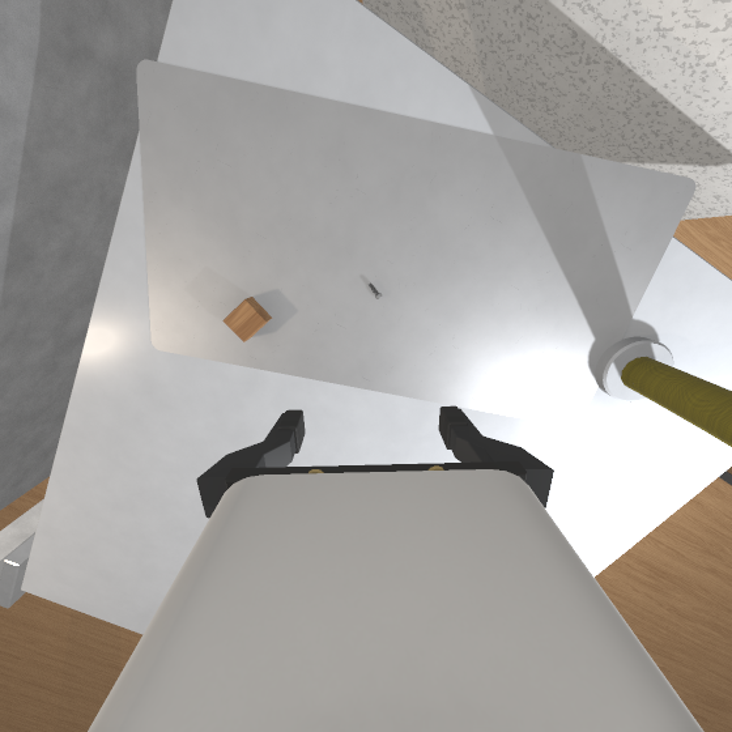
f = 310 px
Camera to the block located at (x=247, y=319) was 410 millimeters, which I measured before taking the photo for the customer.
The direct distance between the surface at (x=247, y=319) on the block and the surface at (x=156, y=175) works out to 199 millimeters.
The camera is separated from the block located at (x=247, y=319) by 410 millimeters.
